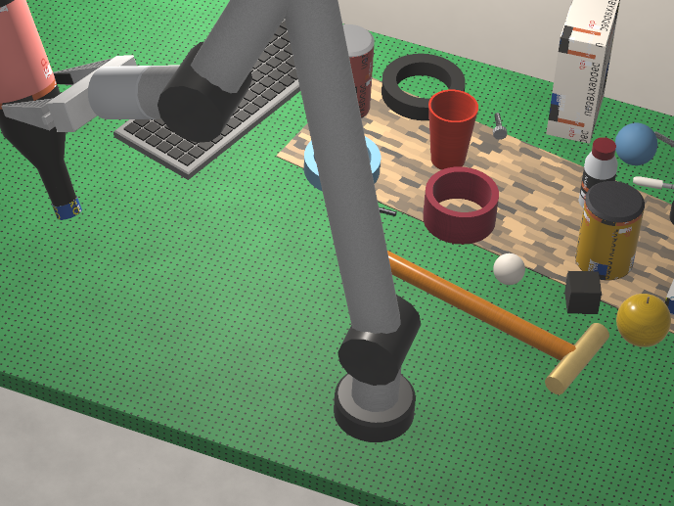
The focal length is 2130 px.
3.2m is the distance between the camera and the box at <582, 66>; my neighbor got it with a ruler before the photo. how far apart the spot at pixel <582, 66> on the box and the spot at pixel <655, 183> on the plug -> approximately 0.21m
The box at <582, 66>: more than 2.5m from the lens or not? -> yes
